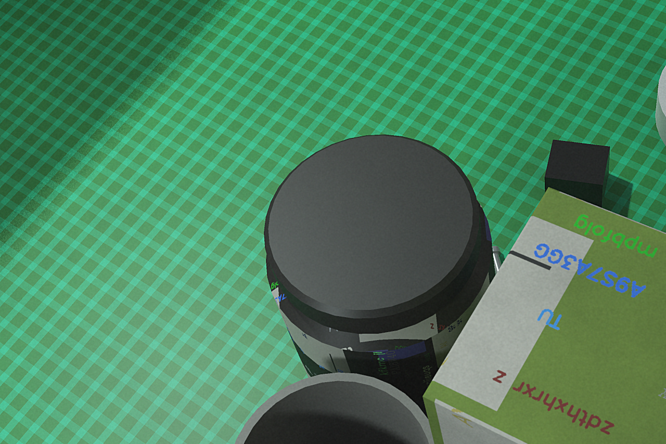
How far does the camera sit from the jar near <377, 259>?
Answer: about 15.2 in
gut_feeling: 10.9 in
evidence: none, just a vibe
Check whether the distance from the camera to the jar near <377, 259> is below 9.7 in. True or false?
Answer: false
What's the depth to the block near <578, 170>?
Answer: about 20.6 in
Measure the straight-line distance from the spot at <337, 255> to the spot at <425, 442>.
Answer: about 2.7 in
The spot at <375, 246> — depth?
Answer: about 15.3 in
